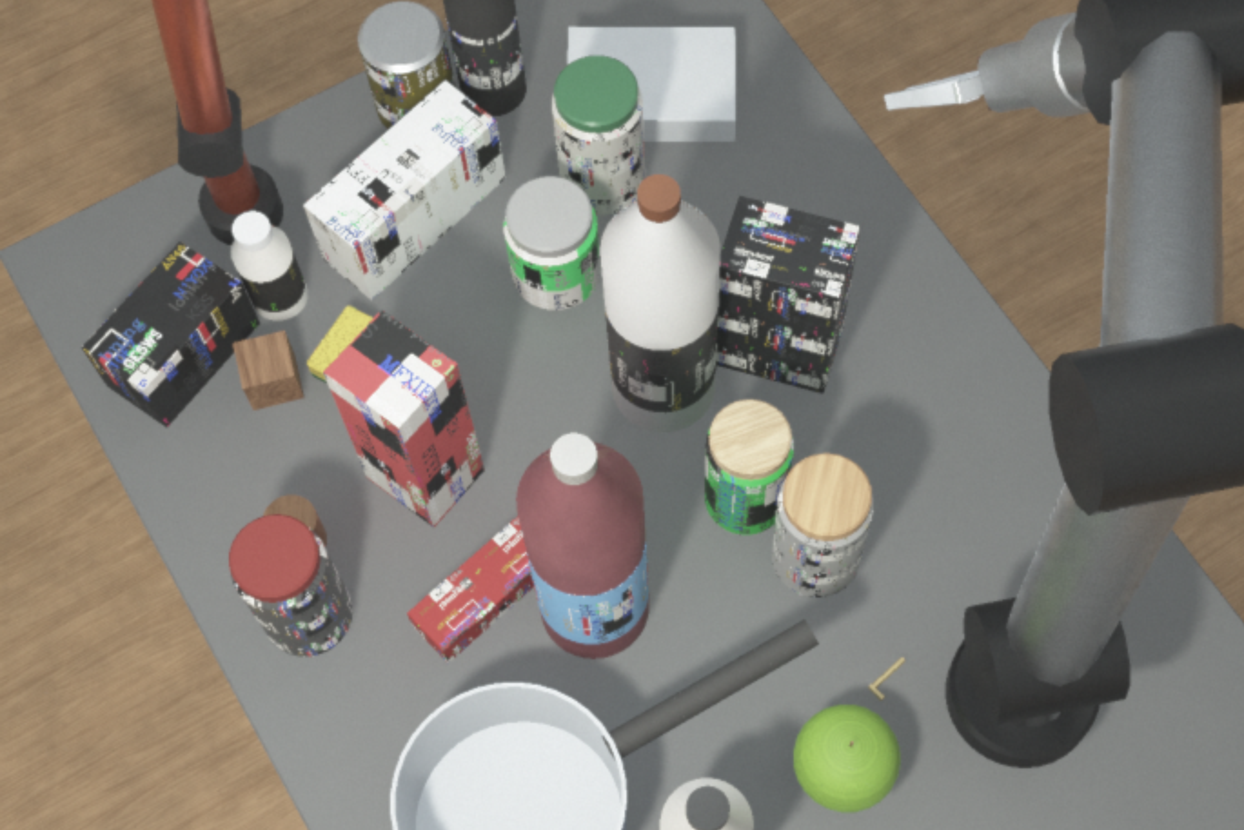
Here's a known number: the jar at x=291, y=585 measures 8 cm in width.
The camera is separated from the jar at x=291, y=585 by 157 cm.
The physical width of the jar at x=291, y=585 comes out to 8 cm.
